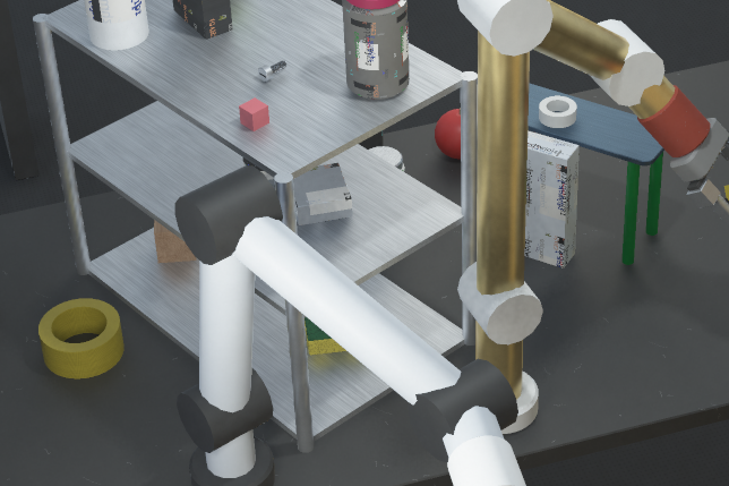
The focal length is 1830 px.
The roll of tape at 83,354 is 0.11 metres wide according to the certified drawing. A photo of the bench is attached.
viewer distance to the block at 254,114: 2.17 metres.
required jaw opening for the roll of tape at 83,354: 0.11 metres.
